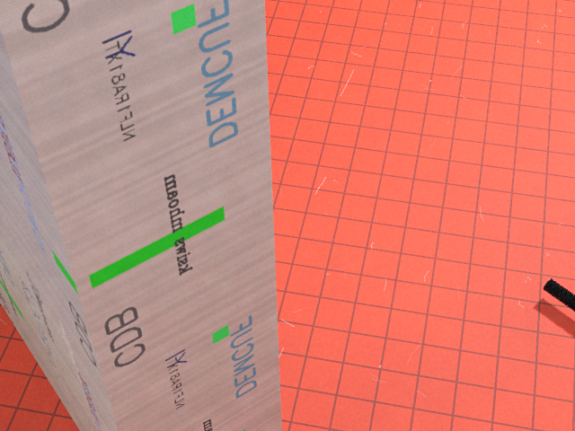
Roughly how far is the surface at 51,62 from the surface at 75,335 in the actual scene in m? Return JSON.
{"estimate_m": 0.104}
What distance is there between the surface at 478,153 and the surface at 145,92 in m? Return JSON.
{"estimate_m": 0.287}
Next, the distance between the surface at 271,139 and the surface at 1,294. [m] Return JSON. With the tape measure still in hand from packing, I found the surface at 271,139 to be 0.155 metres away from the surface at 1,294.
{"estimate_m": 0.155}
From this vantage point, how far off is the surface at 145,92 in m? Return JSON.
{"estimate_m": 0.211}
